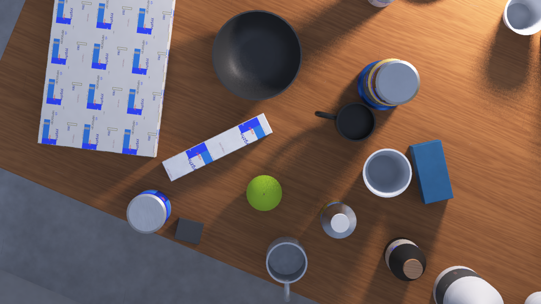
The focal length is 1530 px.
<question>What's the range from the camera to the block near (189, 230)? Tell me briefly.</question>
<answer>2.61 meters or so.</answer>
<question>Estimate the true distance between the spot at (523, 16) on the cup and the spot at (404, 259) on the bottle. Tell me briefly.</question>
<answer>I'd say 0.49 meters.</answer>
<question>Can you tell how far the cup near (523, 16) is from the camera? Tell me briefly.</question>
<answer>Its depth is about 2.62 meters.</answer>
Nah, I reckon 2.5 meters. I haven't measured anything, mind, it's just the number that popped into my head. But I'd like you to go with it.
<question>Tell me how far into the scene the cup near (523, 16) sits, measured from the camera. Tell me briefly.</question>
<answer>I'd estimate 2.62 meters.</answer>
